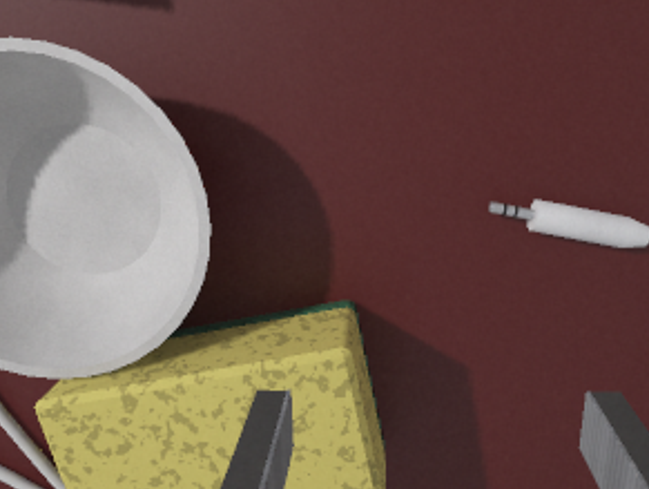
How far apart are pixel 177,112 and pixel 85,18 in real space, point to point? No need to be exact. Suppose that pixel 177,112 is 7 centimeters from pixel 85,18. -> 7 centimeters
